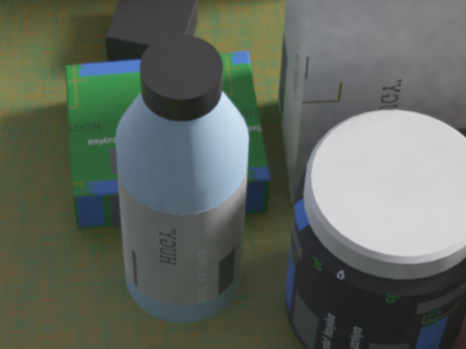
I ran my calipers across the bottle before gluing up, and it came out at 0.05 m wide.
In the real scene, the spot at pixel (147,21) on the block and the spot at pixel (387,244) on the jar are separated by 0.214 m, point to point.
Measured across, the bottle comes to 0.05 m.
